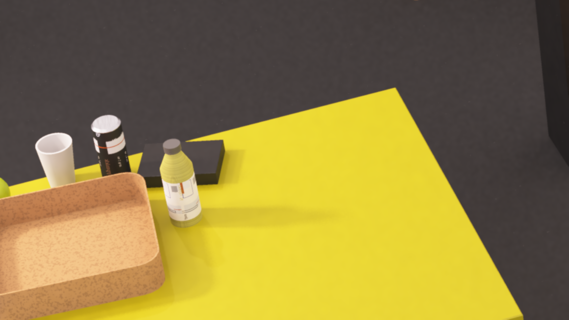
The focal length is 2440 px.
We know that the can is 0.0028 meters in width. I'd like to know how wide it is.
About 0.05 meters, going by the photo. Is 0.0028 meters a typo?
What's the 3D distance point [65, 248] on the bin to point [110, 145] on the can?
0.2 meters
